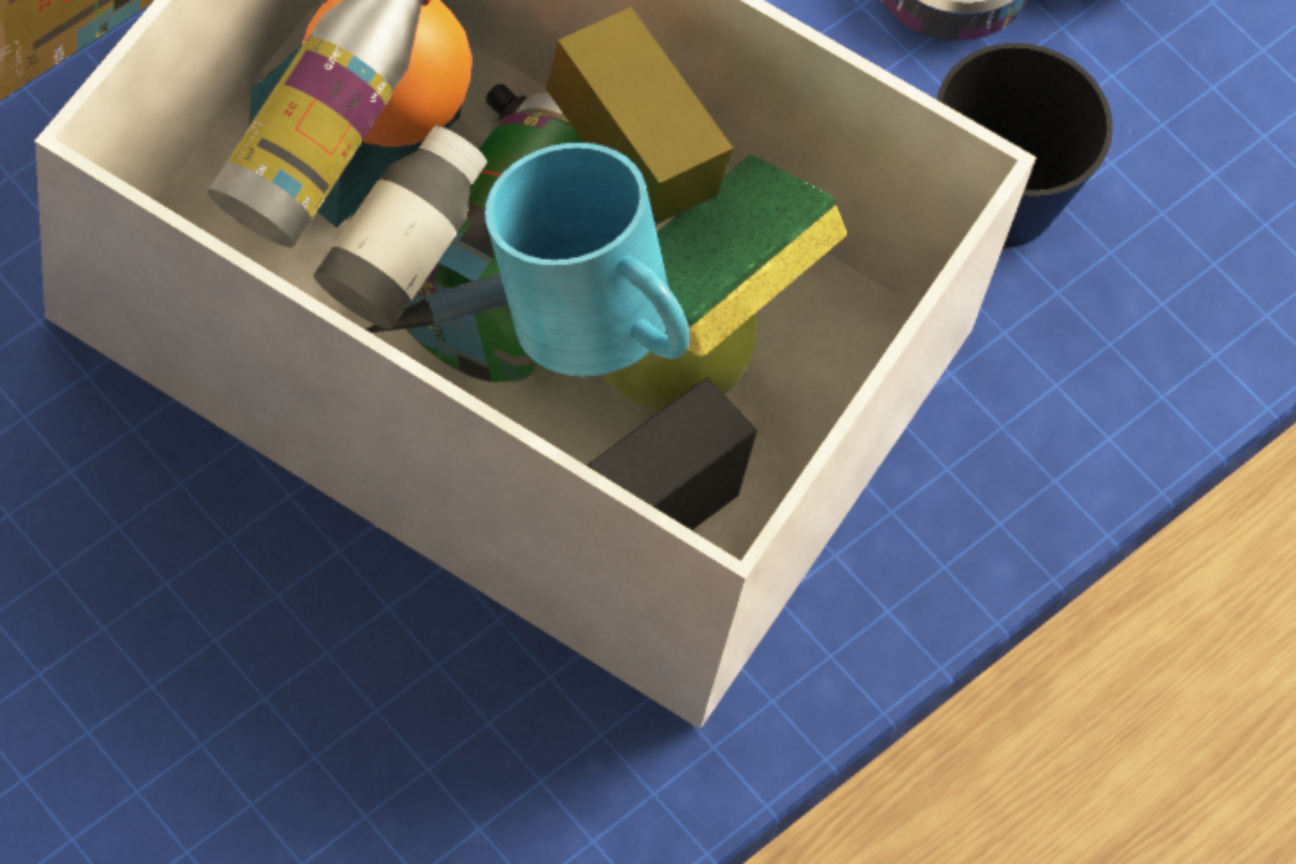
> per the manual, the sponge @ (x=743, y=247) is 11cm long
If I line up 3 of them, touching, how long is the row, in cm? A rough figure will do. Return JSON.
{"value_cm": 33}
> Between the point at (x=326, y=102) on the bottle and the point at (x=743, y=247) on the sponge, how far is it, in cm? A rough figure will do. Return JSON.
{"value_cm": 26}
